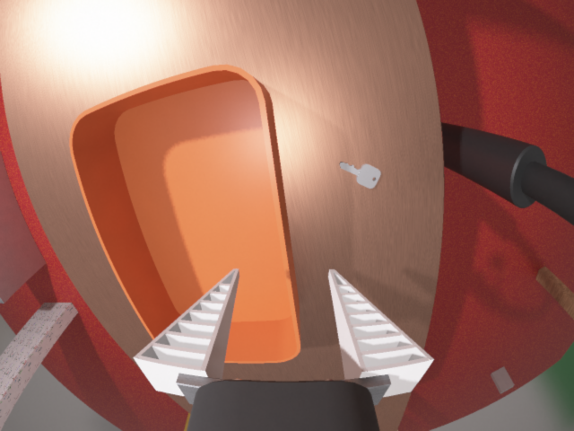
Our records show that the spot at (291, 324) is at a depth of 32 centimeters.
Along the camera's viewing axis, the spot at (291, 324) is 32 centimeters out.
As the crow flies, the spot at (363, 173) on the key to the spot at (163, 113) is 21.9 centimeters.
